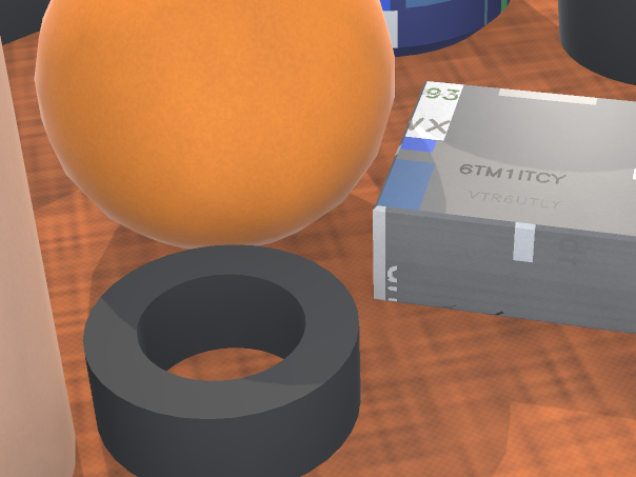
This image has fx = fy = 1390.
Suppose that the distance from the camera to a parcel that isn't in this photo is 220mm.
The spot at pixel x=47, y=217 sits 329mm from the camera.
